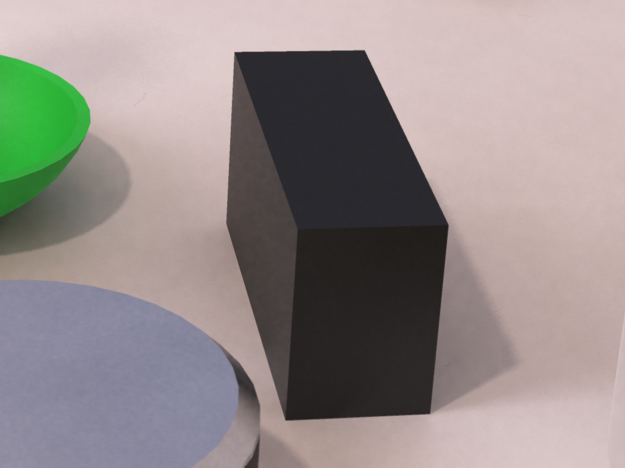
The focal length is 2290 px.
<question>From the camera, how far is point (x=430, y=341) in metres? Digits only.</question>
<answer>0.456</answer>
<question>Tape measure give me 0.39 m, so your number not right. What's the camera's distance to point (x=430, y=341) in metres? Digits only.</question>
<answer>0.39</answer>
